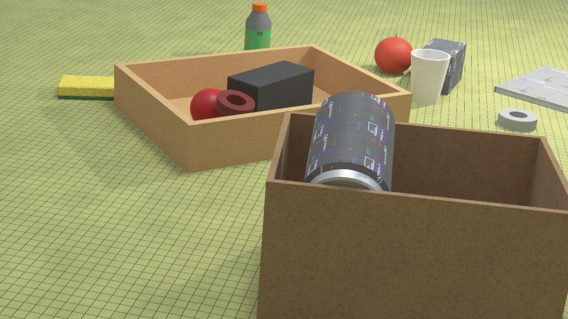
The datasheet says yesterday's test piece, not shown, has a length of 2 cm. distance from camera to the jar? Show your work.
Actual span ≈ 8.5 cm
Endpoints: (312, 134), (393, 143)
Apparent span = sqrt((393 - 312)^2 + (143 - 134)^2) = 81 px
Focal length ≈ 850 px
Depth = focal length * actual span / apparent span = 850 * 8.5 / 81 = 89.2 cm
